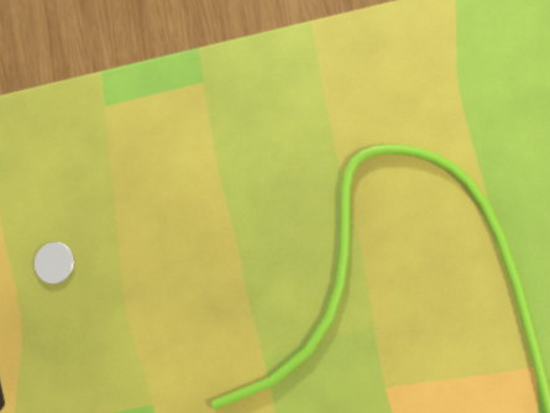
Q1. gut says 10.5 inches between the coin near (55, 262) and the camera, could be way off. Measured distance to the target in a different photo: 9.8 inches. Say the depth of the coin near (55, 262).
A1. Maybe 14.9 inches.

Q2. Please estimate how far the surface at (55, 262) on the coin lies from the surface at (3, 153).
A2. ~2.5 inches

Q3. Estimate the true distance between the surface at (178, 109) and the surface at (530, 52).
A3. Straight line: 6.7 inches.

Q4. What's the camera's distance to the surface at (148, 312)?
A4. The camera is 14.4 inches from the surface at (148, 312).

